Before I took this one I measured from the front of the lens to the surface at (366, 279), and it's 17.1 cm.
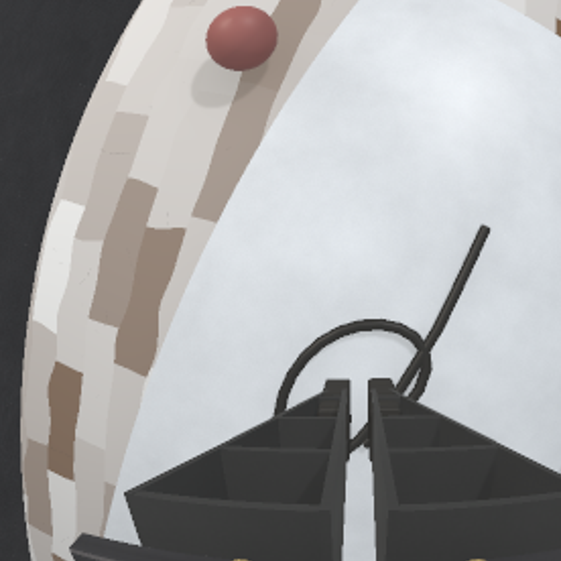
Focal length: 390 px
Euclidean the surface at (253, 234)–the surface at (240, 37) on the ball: 9.4 cm
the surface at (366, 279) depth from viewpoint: 17.1 cm
